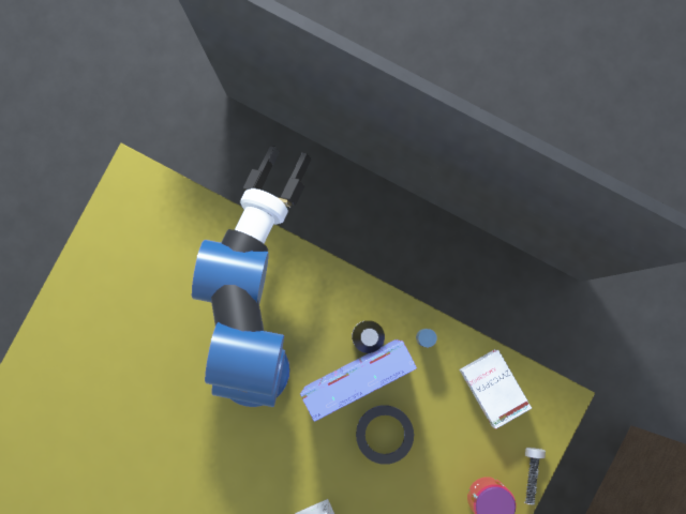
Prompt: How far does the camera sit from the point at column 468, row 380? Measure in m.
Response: It's 2.3 meters away.

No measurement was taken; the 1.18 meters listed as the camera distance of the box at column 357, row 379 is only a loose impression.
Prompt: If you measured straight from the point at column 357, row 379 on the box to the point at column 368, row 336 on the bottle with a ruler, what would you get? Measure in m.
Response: 0.09 meters

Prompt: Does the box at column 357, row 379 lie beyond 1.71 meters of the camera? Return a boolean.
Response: true

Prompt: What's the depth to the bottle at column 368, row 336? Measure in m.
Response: It's roughly 2.13 meters from the lens.

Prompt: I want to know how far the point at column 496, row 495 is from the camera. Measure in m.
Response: Its depth is about 2.21 meters.

